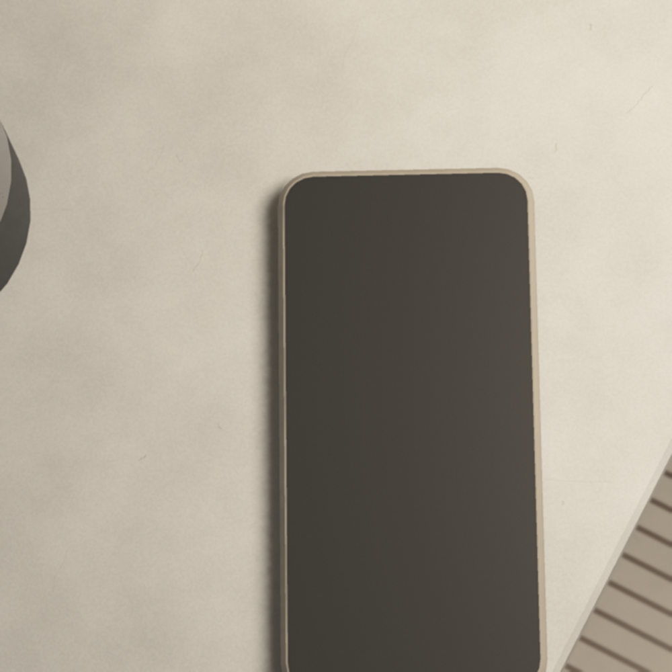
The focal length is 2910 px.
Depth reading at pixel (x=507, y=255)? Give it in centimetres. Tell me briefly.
Roughly 83.5 centimetres from the viewpoint.

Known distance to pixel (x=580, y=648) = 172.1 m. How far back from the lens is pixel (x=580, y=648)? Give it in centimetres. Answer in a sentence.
172.1 m can't be right. It looks like about 172.1 centimetres.

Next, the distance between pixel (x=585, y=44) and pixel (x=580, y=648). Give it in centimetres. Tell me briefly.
Approximately 90.6 centimetres.

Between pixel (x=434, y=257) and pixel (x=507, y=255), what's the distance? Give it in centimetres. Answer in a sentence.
I get 2.1 centimetres.

